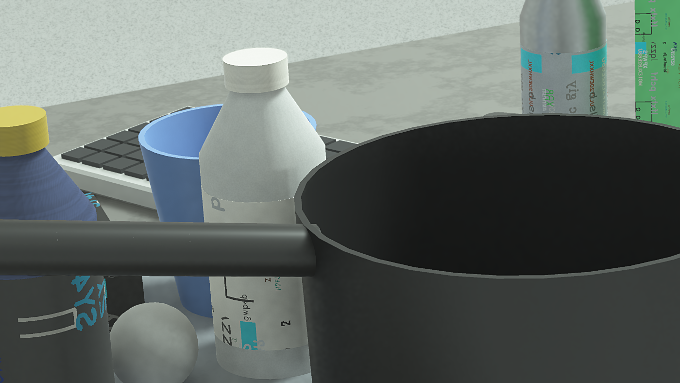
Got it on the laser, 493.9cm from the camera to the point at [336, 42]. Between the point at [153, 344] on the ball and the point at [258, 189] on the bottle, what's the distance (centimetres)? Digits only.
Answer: 8.6
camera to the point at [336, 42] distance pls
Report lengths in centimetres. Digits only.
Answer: 493.9
